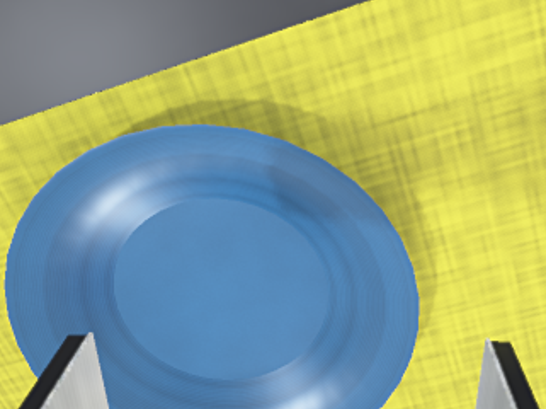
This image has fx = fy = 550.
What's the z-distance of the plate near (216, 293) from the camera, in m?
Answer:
0.223 meters
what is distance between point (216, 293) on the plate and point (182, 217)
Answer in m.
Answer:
0.036 meters
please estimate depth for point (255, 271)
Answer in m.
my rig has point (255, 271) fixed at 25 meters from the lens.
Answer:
That 25 meters doesn't fit this picture. I'd estimate 0.217 meters.
